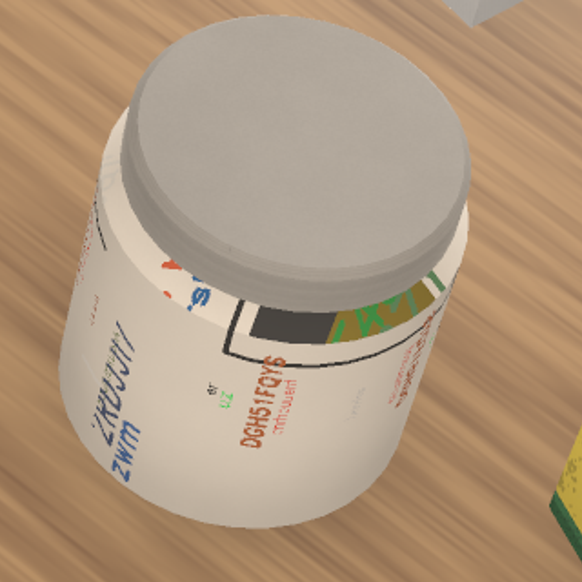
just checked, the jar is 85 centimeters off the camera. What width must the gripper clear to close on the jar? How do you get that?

Depth = 85.0 cm (given)
Endpoints: (92, 214), (437, 329)
Apparent size = sqrt((437 - 92)^2 + (329 - 214)^2) = 364 px
Focal length ≈ 3750 px
Actual size = depth * apparent size / focal length = 85.0 * 364 / 3750 = 8.3 cm
